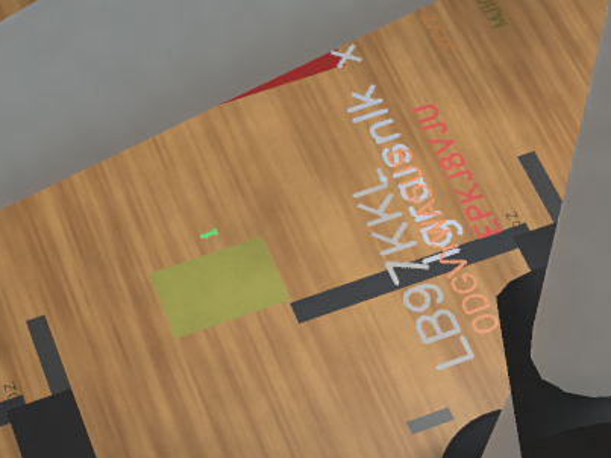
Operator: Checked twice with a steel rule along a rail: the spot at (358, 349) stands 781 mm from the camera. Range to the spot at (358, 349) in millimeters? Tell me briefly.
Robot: The stated value is 781 mm.
